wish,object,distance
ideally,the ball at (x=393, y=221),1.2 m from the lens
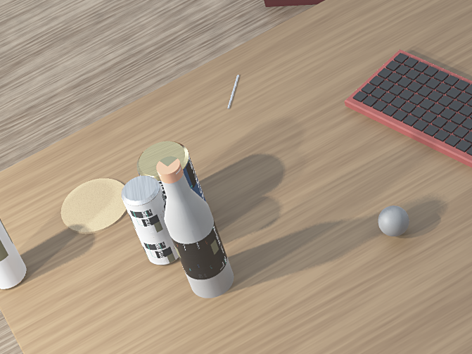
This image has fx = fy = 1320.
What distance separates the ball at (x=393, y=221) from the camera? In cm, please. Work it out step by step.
Physical size ~ 4.0 cm
Opposite edges: (379, 227), (407, 214)
Size in the image = sqrt((407 - 379)**2 + (227 - 214)**2) = 31 px
Distance from the camera = focal length * physical size / size in the image = 1320 * 4.0 / 31 = 170.3 cm
